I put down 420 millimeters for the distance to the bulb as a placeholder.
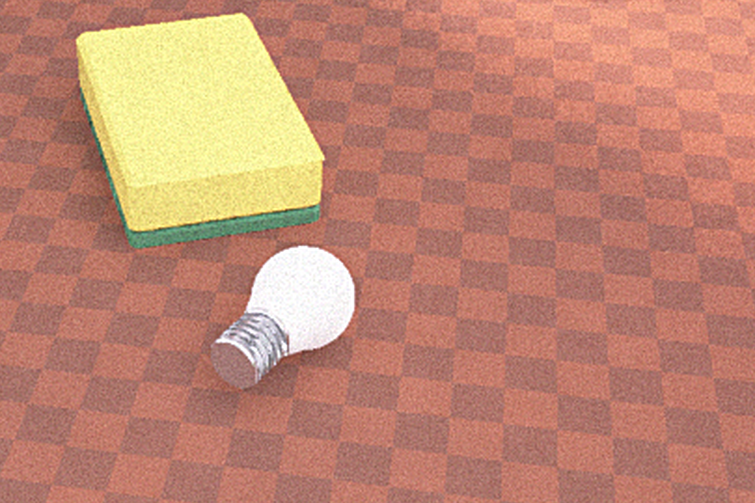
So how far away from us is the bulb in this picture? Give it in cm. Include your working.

Actual size ≈ 4.7 cm
Edge pixels: (223, 378), (338, 263)
Size in pixels = √((338 - 223)² + (378 - 263)²) = 163 px
Focal length ≈ 1360 px
Distance from the camera = focal length · actual size / size in pixels = 1360 · 4.7 / 163 = 39.2 cm
